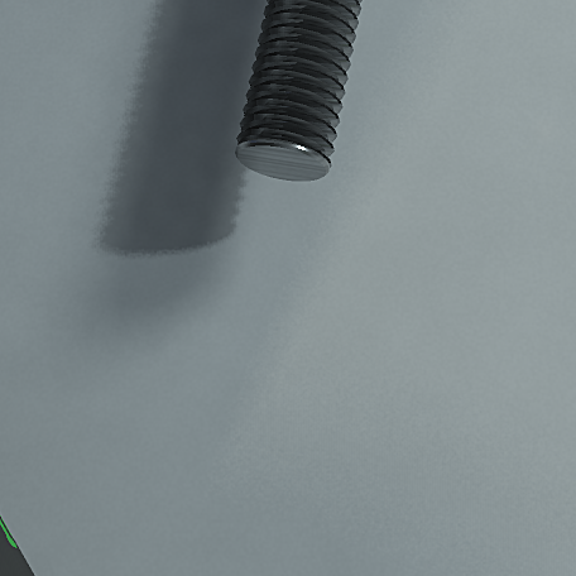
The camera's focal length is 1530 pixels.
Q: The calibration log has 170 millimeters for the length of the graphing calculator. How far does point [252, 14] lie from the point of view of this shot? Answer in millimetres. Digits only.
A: 274
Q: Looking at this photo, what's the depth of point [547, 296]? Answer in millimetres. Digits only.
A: 255
